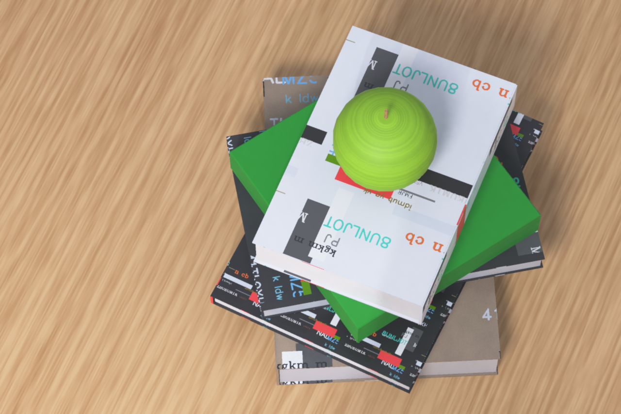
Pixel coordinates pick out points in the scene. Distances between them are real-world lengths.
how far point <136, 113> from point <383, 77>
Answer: 22 cm
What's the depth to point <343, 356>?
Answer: I'd estimate 171 cm.
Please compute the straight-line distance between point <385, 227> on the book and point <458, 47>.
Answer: Just about 25 cm.
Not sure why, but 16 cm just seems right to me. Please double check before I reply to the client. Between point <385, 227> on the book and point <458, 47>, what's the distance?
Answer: I'd say 25 cm.
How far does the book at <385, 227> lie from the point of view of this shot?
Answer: 167 cm from the camera.
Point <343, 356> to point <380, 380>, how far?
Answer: About 5 cm, straight-line.
